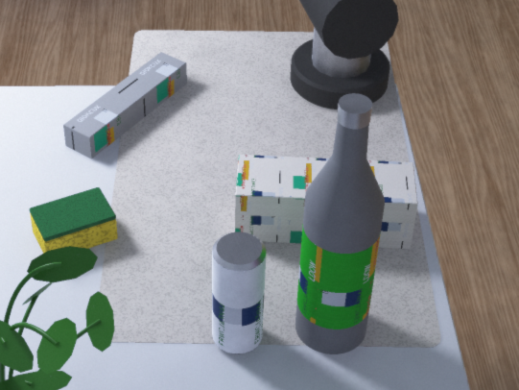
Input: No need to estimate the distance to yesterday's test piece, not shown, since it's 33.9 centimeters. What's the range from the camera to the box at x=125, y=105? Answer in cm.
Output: 137.4
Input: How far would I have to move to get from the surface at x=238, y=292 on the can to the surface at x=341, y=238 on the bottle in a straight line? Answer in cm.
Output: 11.9
